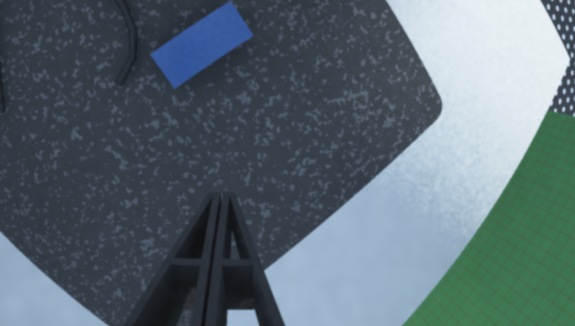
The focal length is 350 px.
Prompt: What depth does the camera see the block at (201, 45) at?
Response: Around 16.9 cm.

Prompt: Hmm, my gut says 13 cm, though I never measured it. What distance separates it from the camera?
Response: Around 16.9 cm.

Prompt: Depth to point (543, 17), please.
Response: Around 25.4 cm.

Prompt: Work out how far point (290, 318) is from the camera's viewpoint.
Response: Around 25.6 cm.

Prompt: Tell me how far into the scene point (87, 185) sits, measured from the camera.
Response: Around 18.7 cm.

